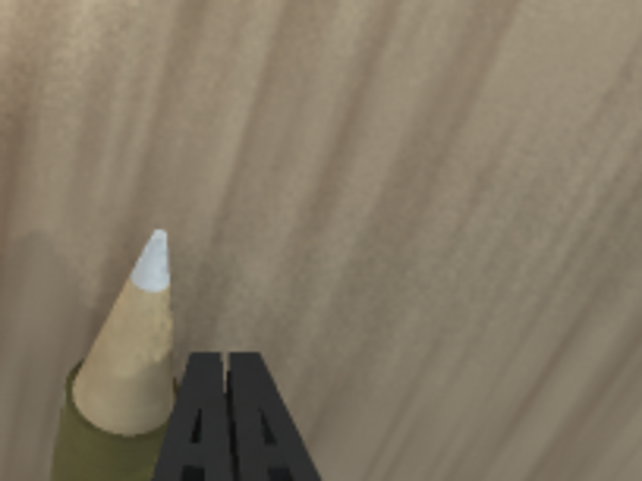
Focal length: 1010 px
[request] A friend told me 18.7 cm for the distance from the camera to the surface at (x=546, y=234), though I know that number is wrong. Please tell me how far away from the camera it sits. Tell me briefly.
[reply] Around 14.8 cm.
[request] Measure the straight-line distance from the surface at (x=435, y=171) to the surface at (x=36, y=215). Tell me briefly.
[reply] roughly 5.4 cm
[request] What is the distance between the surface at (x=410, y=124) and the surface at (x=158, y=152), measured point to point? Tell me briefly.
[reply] Close to 3.3 cm.
